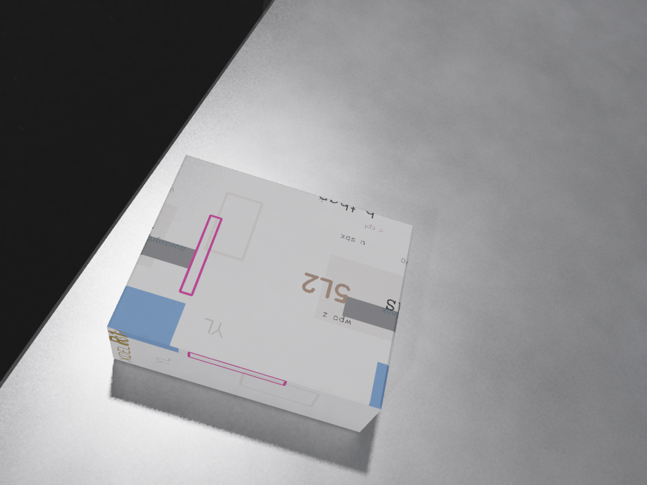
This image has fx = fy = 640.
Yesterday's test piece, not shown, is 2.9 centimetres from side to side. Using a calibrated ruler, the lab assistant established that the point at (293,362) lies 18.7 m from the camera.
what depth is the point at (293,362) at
Roughly 18.7 centimetres. The 18.7 m figure must have the wrong number or unit.
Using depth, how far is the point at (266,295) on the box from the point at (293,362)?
2.3 centimetres.
